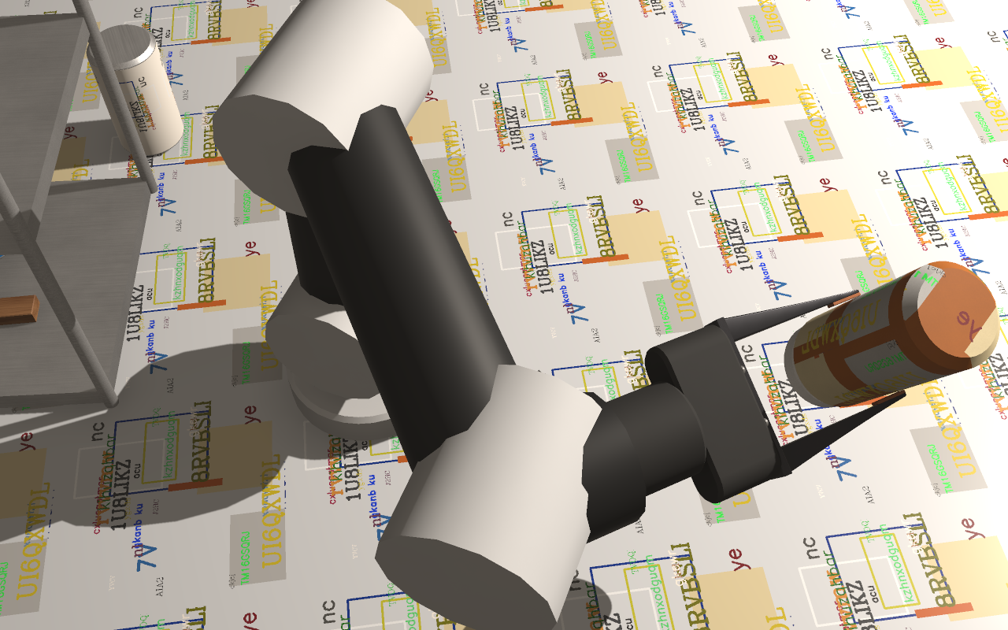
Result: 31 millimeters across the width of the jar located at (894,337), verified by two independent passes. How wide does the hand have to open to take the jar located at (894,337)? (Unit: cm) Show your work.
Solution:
Real span = 3.1 cm (as stated)
Answer: 3.1 cm
